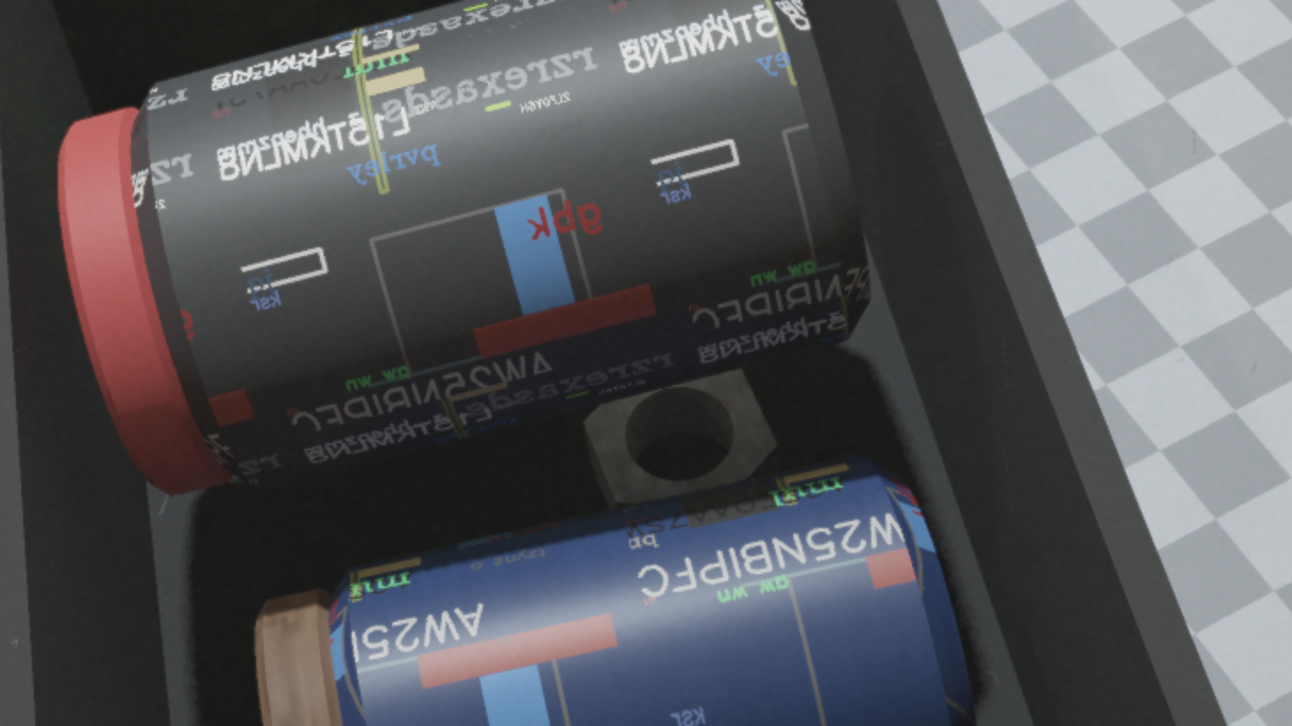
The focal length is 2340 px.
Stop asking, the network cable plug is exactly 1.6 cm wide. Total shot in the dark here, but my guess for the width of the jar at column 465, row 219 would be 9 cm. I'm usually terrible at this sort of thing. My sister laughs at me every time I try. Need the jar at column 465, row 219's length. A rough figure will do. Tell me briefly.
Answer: 15 cm or so.
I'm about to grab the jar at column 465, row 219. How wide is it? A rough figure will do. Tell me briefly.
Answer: 8 cm
